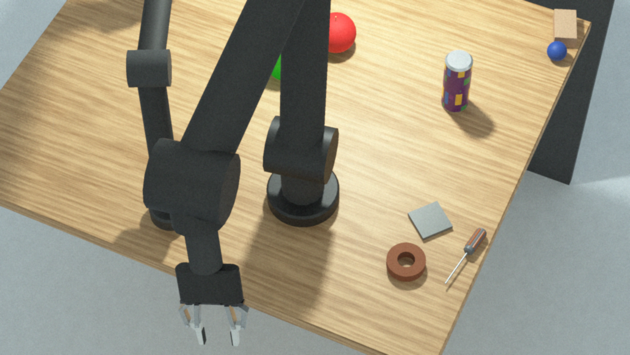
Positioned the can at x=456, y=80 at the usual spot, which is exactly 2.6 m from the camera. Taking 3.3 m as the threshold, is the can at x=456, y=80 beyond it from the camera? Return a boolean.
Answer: False
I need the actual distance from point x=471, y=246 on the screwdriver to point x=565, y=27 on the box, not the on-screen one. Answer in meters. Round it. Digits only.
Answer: 0.6
